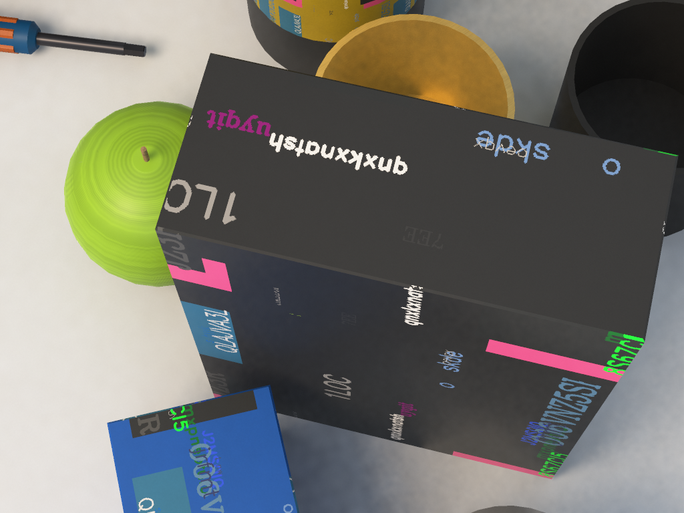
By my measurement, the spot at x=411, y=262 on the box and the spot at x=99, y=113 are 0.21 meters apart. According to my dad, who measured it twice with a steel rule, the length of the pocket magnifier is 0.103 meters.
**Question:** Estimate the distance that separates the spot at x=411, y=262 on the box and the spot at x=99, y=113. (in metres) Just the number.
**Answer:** 0.21

